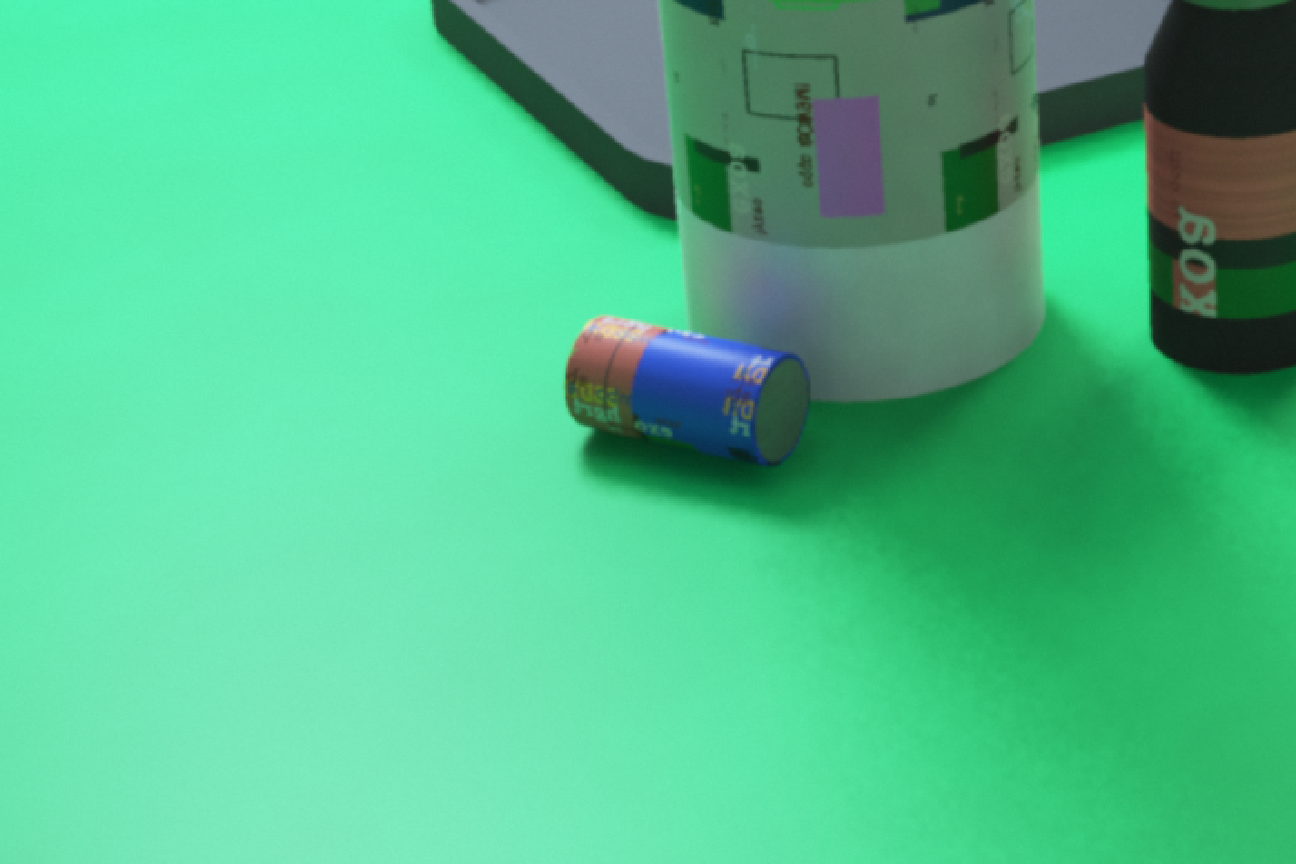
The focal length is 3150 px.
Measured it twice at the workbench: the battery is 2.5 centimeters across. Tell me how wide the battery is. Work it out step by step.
Physical span ≈ 2.5 cm (given)
So the width is 2.5 cm.
